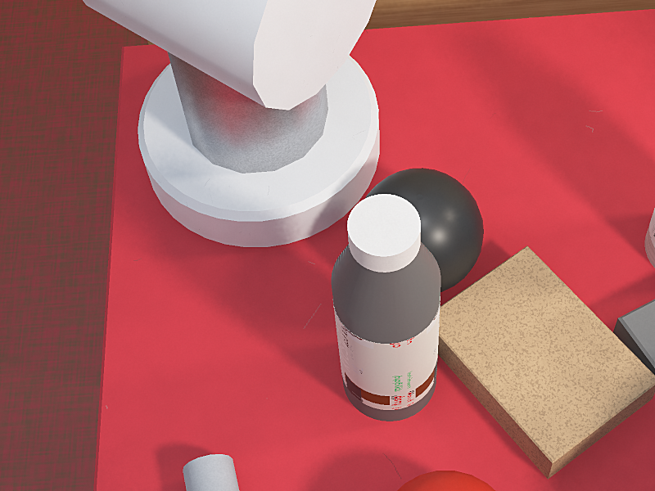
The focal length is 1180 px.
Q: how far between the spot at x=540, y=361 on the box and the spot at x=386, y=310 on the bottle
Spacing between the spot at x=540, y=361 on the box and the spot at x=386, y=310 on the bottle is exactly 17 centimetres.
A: 17 centimetres
